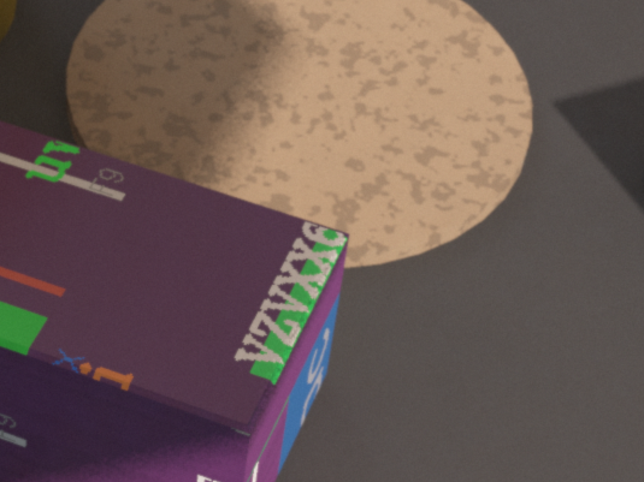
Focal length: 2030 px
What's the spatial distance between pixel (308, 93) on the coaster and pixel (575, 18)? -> 65 millimetres
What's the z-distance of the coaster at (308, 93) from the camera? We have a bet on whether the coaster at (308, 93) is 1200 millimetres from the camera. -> 388 millimetres
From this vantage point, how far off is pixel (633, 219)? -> 379 millimetres
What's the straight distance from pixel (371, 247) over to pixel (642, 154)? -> 63 millimetres
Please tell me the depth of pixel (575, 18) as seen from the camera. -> 420 millimetres
